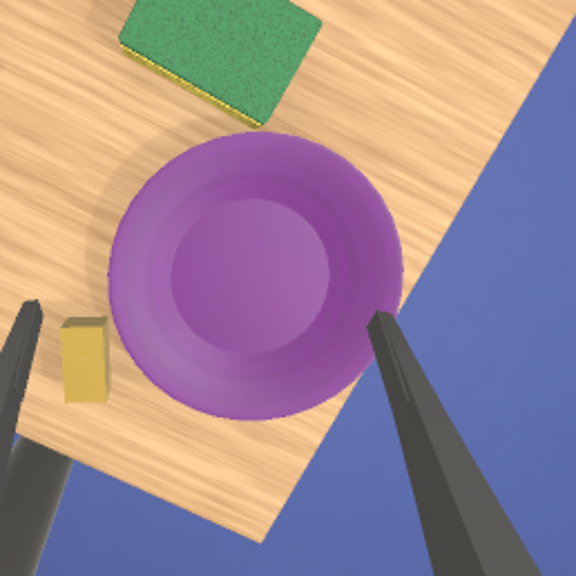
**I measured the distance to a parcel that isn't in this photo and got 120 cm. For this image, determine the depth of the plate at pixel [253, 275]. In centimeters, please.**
30.1

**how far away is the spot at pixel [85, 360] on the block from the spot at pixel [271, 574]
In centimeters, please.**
107.6

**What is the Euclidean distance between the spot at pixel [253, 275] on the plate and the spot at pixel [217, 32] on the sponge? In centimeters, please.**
14.3

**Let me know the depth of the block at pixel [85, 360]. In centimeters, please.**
26.4

